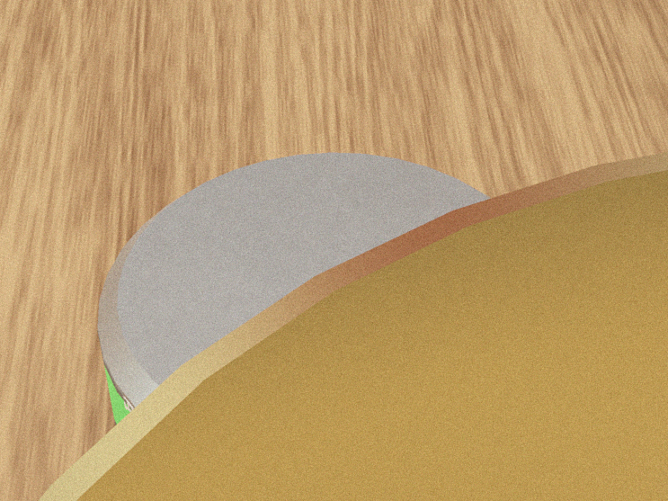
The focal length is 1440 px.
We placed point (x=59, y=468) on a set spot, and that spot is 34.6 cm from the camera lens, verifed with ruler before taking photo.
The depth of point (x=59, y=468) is 34.6 cm.
